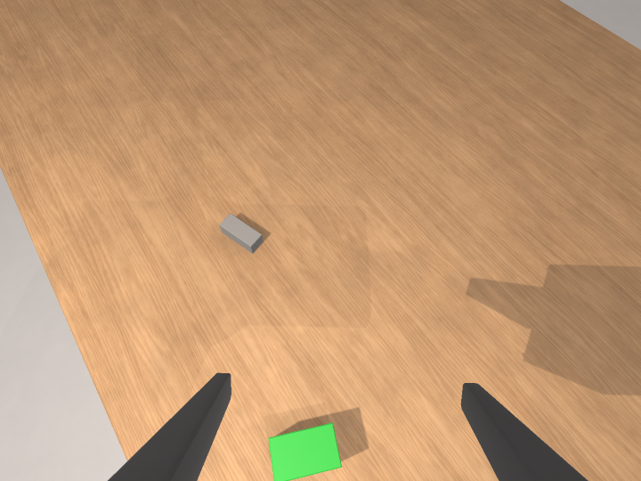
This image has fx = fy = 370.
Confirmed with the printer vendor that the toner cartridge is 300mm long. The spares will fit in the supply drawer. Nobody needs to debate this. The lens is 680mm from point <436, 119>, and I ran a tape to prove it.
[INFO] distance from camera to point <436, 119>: 680mm.
